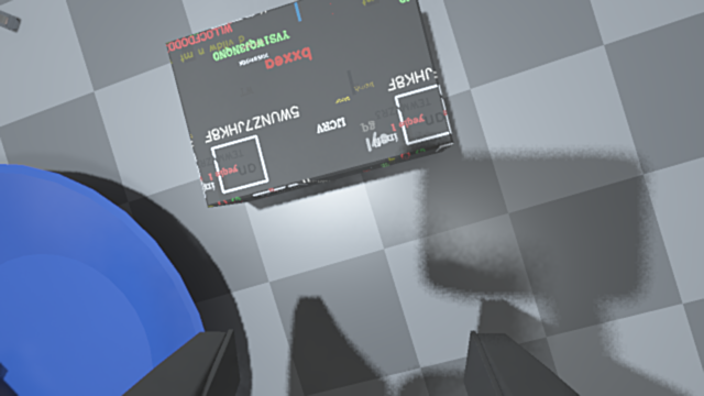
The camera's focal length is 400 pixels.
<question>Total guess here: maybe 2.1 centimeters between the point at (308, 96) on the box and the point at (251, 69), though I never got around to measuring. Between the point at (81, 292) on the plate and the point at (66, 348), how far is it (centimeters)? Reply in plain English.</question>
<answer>From the point at (81, 292) on the plate to the point at (66, 348) it is 2.3 cm.</answer>
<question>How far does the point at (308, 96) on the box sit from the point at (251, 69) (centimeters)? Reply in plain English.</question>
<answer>In the real scene, the point at (308, 96) on the box and the point at (251, 69) are separated by 1.8 cm, point to point.</answer>
